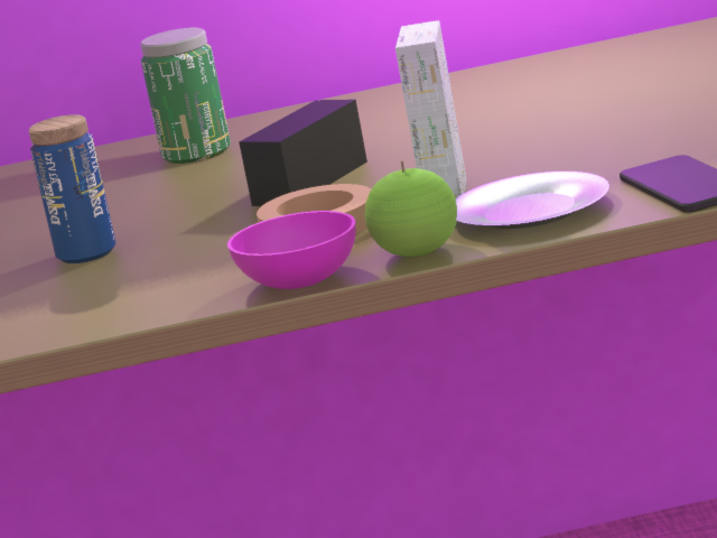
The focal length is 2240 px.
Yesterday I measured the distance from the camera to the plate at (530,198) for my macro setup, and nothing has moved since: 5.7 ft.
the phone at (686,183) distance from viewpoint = 5.6 ft
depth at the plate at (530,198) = 5.7 ft
